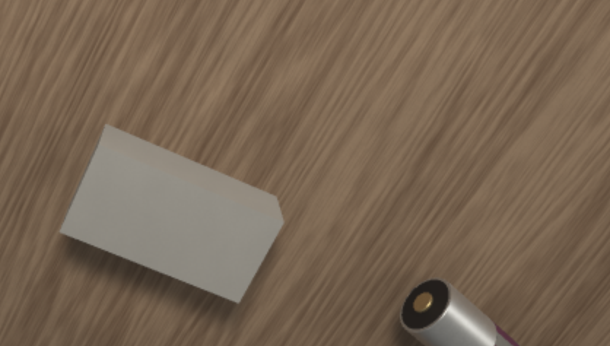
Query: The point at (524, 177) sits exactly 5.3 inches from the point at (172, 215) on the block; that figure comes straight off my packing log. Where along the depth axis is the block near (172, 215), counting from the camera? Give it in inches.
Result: about 9.4 inches
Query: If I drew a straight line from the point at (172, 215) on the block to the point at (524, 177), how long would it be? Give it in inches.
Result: 5.3 inches
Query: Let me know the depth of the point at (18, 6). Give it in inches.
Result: about 8.7 inches
